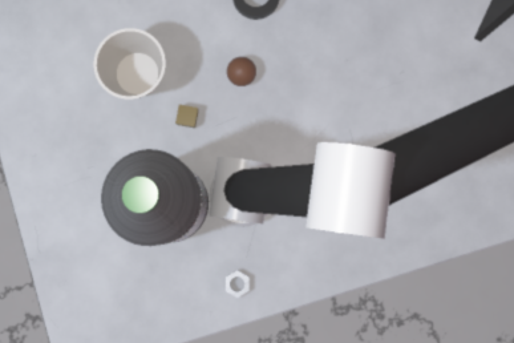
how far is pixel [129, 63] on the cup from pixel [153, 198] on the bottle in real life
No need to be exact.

about 0.35 meters

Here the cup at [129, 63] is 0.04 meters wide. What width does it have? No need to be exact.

0.04 meters

